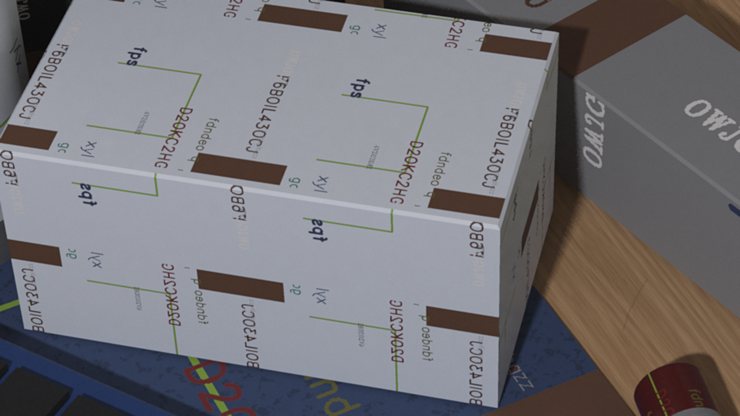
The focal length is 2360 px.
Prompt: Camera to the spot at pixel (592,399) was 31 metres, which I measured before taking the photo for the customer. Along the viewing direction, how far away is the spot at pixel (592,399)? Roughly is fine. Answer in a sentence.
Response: Roughly 0.6 metres. The 31 metres figure must have the wrong number or unit.

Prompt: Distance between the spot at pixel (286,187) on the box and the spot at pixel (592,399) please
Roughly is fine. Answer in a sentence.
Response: It's about 0.1 metres.

